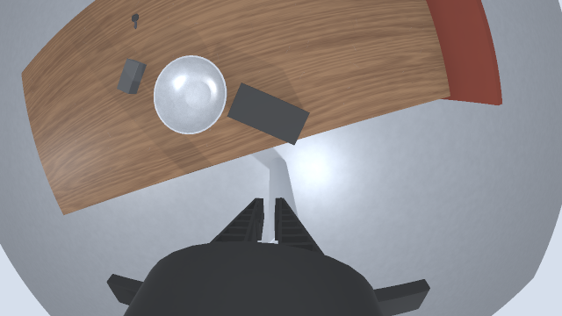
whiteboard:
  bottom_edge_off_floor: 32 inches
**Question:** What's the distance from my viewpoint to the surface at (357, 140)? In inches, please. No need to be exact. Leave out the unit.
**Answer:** 46

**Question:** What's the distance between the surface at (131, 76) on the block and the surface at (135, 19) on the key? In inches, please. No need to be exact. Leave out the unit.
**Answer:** 6

